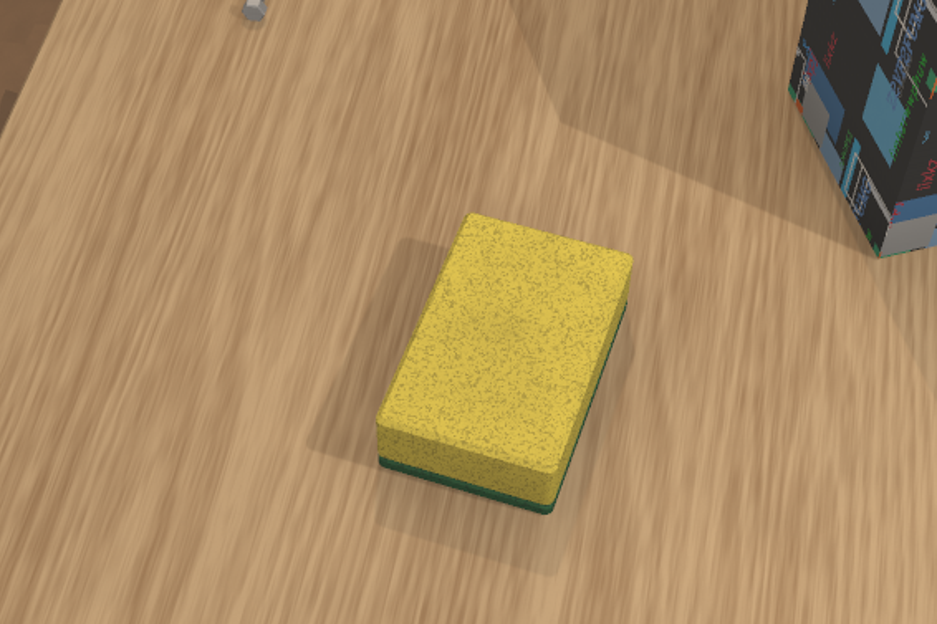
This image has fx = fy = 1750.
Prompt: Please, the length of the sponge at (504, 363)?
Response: It's about 4.2 in long.

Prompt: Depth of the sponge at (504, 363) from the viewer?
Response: 24.9 in or so.

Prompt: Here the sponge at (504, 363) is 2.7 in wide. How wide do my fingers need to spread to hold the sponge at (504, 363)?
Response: 2.7 in wide.

